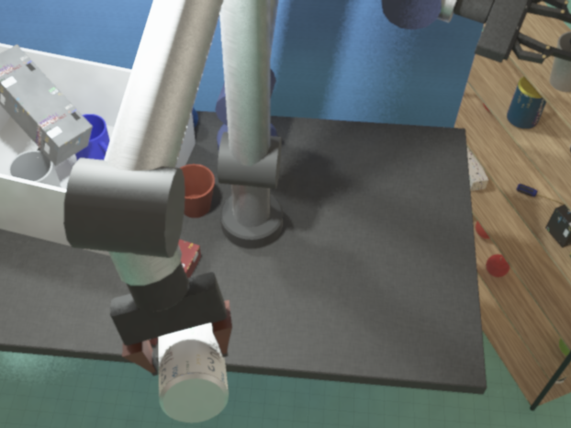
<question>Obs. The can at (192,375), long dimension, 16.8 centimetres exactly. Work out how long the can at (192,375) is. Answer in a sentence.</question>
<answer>The true length of the can at (192,375), not its pixel size, is 16.8 centimetres.</answer>
